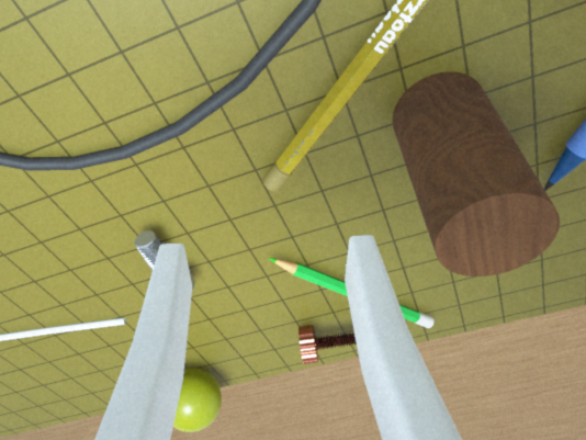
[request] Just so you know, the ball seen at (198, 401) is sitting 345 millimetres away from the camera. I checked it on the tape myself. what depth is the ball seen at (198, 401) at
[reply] 345 millimetres
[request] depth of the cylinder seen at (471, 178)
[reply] 174 millimetres
